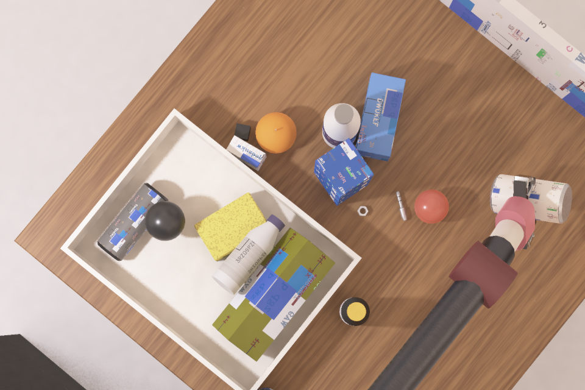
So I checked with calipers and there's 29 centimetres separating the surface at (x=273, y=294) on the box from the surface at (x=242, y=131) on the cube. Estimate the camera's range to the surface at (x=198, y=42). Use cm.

246 centimetres

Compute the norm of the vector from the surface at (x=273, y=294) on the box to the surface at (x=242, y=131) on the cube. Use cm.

29 centimetres

